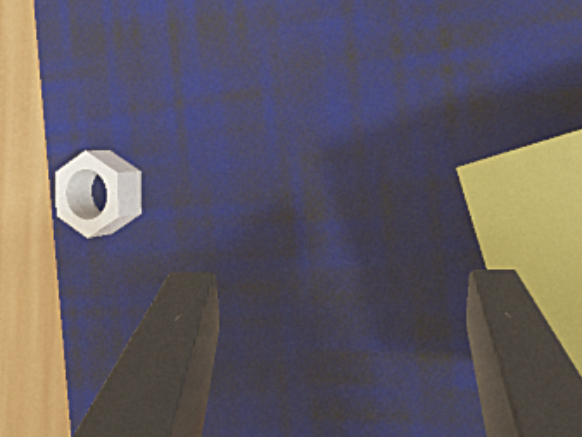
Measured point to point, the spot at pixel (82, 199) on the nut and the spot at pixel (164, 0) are 4.7 centimeters apart.
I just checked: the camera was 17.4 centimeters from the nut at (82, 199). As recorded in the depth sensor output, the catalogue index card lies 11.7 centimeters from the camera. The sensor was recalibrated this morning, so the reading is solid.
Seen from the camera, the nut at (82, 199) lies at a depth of 17.4 centimeters.
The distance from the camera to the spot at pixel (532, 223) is 10.2 centimeters.
